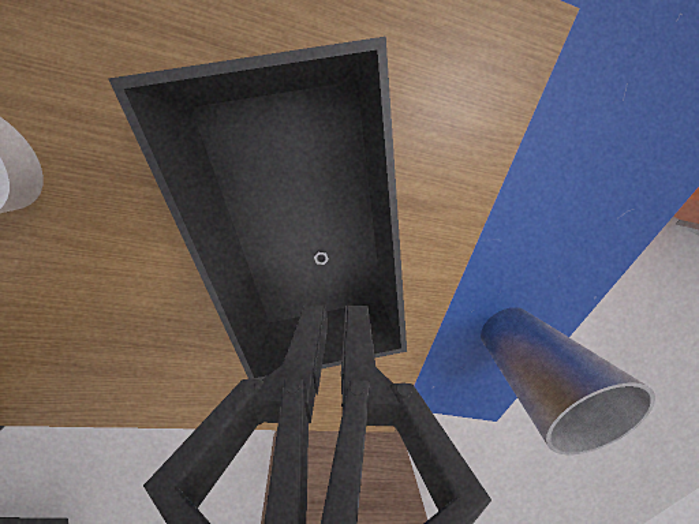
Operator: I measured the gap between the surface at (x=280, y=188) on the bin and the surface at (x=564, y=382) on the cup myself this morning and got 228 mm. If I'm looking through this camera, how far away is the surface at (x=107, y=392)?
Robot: 230 mm.
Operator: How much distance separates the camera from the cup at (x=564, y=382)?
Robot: 168 mm.
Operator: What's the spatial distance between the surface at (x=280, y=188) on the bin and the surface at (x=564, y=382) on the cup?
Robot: 228 mm.
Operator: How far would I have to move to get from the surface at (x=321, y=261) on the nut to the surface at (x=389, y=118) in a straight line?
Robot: 111 mm.
